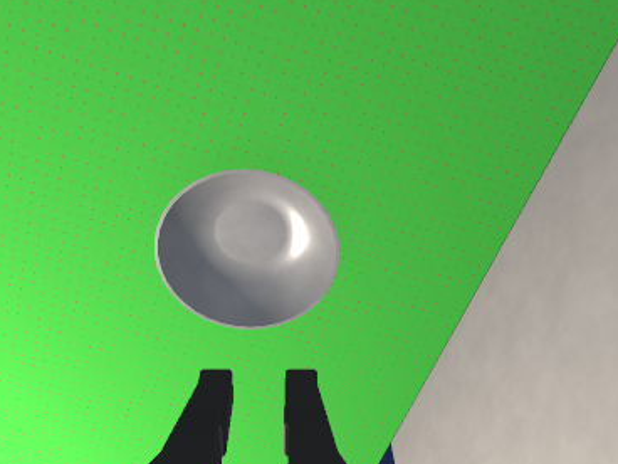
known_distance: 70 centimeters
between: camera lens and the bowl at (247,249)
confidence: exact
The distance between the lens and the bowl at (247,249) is 70 centimeters.
